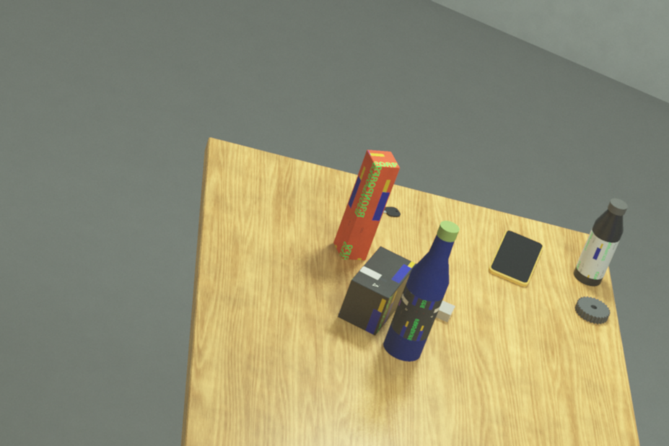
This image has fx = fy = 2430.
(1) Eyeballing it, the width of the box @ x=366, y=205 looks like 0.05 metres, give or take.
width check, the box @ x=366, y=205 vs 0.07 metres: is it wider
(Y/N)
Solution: N
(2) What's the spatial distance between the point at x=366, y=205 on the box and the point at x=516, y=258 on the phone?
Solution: 0.33 metres
